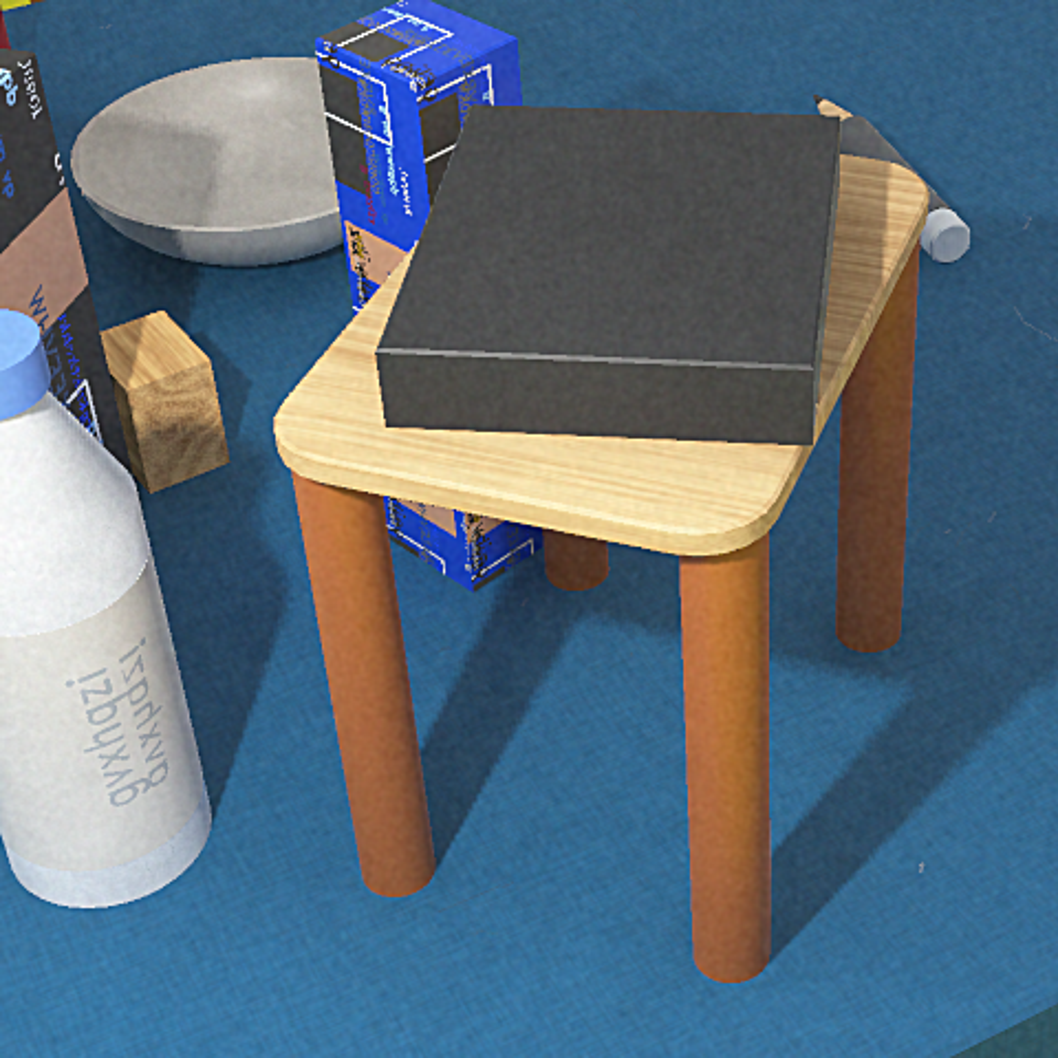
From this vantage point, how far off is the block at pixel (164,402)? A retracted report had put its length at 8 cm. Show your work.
Physical size ≈ 5.8 cm
Endpoints: (148, 316), (186, 480)
Size in the image = √((186 - 148)² + (480 - 316)²) = 168 px
Focal length ≈ 2170 px
Distance = focal length · physical size / size in the image = 2170 · 5.8 / 168 = 74.9 cm
